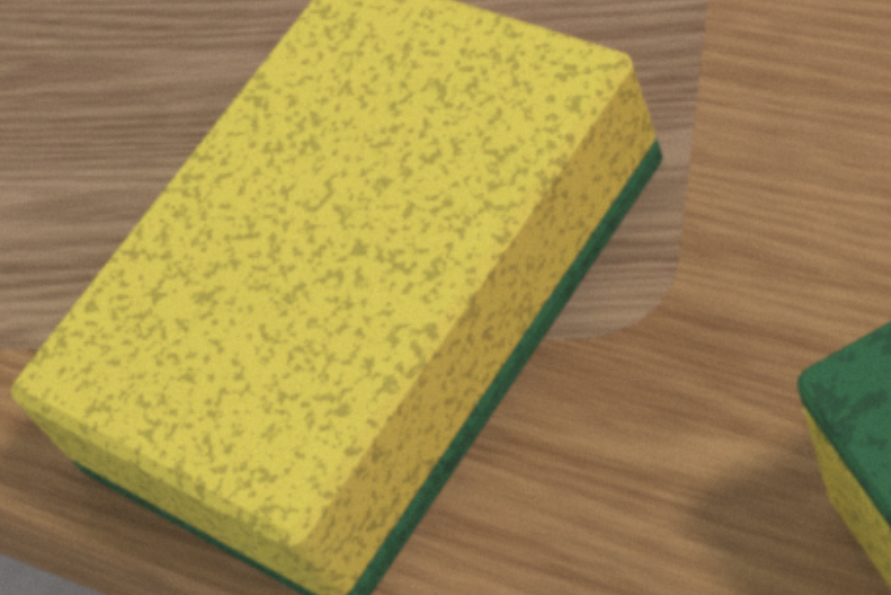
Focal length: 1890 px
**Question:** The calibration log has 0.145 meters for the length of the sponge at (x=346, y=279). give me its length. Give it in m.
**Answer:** 0.145 m

